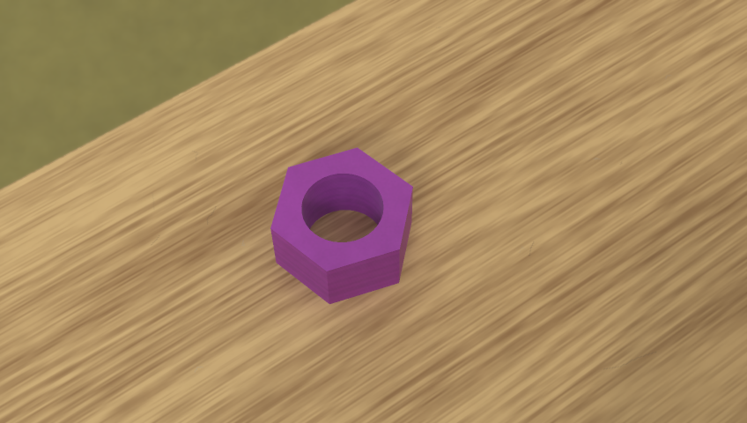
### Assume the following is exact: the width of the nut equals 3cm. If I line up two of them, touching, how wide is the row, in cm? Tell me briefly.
It works out to 6 cm.

